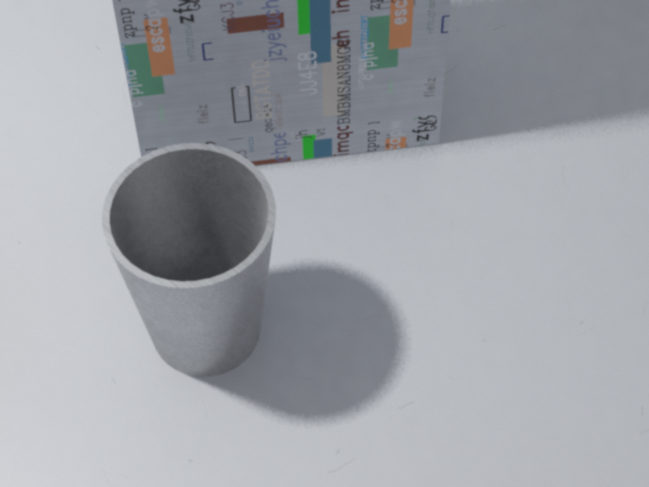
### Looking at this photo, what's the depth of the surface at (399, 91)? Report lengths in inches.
It's roughly 28.8 inches from the lens.

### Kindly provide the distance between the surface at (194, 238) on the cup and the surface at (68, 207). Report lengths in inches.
Roughly 3.3 inches in a straight line.

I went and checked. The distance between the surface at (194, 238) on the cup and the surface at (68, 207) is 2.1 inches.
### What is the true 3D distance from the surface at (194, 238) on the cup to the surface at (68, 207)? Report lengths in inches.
According to the information above, 2.1 inches.

